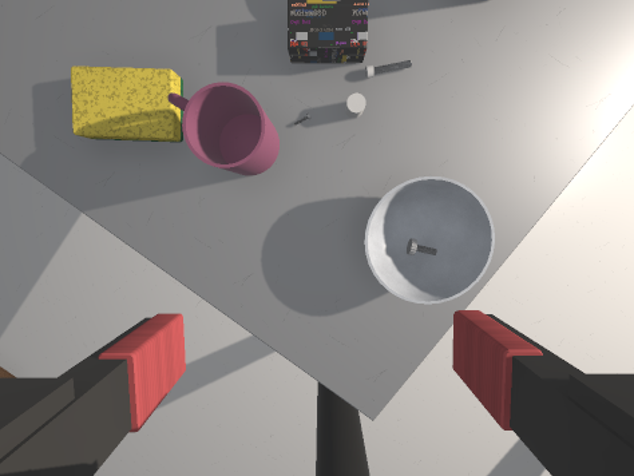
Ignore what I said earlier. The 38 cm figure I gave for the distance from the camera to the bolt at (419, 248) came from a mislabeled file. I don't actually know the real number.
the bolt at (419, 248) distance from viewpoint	38.6 cm
